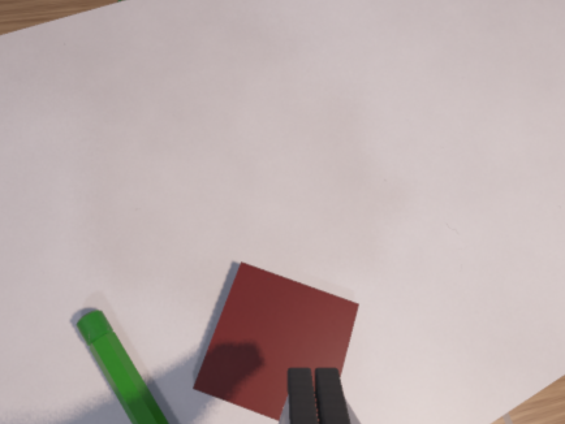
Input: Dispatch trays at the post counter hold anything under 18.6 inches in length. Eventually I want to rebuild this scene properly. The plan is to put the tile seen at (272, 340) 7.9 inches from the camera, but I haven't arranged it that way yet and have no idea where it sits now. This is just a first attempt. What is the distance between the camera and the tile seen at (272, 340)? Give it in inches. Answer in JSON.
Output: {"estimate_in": 6.2}
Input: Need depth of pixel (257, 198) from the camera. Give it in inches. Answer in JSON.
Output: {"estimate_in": 7.3}
